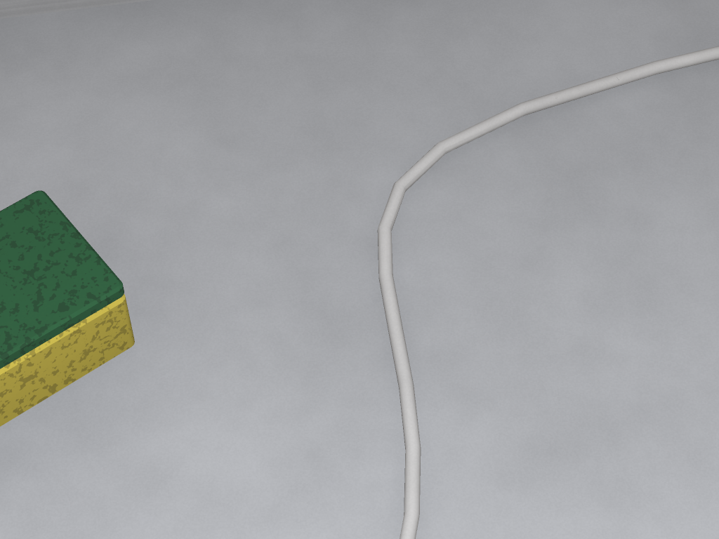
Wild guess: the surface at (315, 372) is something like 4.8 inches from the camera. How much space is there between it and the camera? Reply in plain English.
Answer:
It's about 24.3 inches away.
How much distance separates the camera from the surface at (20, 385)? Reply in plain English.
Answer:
Maybe 23.4 inches.
